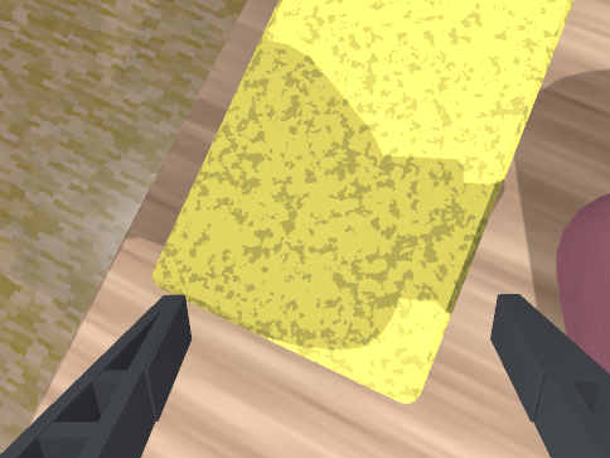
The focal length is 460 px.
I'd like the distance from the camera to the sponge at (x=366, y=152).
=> 0.117 metres
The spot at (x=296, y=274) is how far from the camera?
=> 0.117 metres
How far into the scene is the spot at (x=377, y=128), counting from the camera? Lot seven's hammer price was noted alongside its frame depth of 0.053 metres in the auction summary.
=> 0.117 metres
